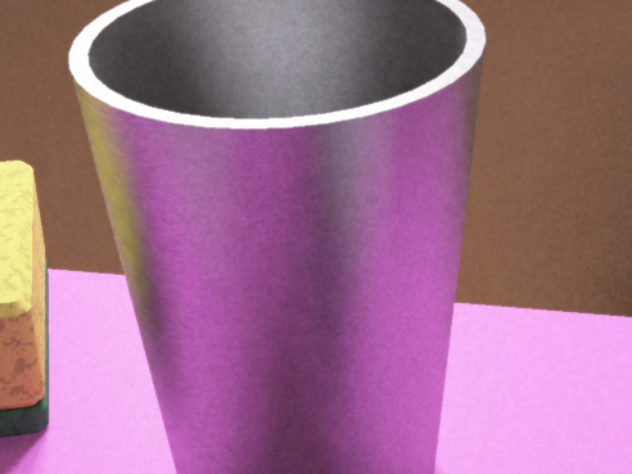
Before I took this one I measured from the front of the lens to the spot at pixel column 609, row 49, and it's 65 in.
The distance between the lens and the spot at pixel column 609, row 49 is 65 in.
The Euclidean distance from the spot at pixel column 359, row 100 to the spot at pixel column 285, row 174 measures 1.9 in.
